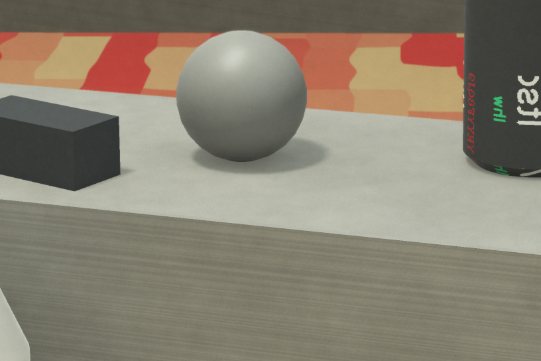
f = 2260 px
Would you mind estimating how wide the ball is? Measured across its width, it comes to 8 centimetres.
8 centimetres
